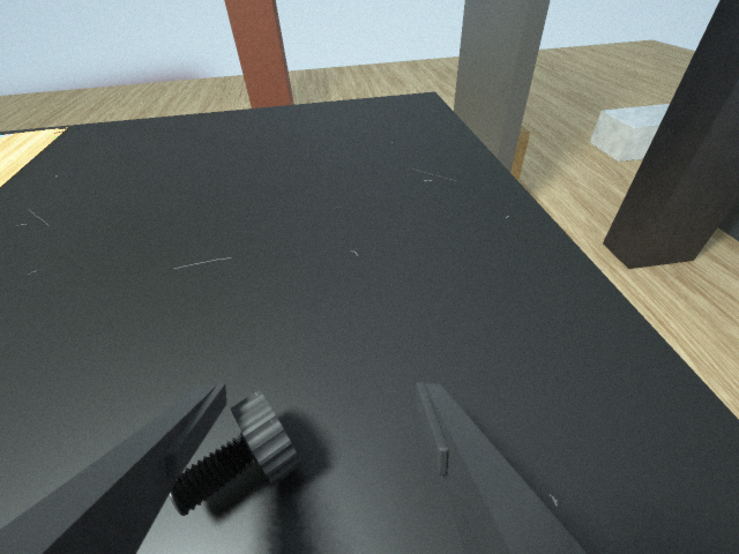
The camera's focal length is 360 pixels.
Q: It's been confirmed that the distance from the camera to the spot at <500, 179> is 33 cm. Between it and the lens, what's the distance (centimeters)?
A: 33 cm
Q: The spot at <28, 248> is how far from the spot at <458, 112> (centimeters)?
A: around 215 cm
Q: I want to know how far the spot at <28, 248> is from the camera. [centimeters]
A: around 28 cm
